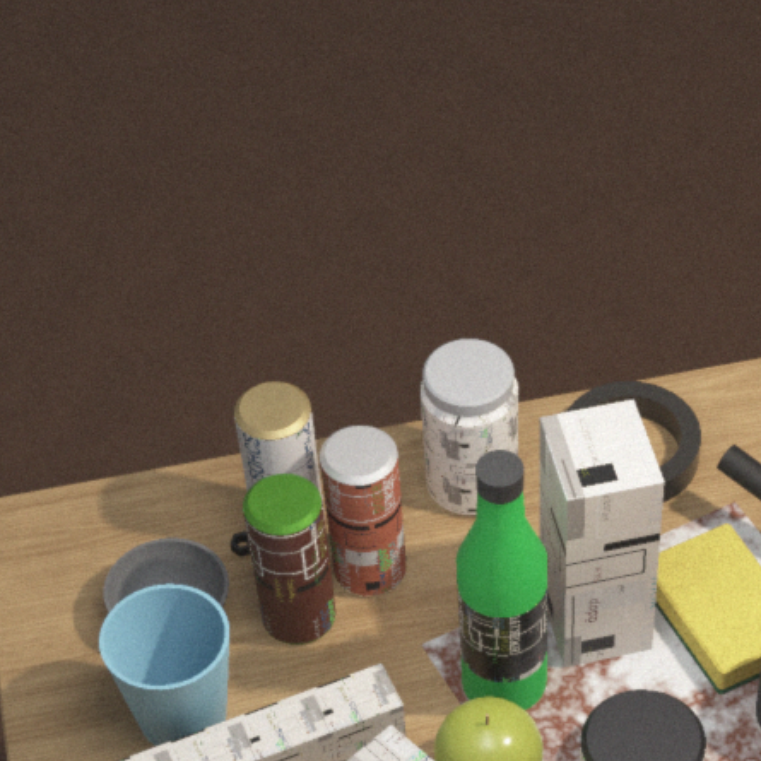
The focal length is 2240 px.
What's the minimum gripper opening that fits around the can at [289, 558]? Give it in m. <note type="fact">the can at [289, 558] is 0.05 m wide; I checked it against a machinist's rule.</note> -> 0.05 m
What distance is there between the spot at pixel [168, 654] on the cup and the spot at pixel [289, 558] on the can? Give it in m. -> approximately 0.11 m
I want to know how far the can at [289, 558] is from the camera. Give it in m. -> approximately 1.45 m
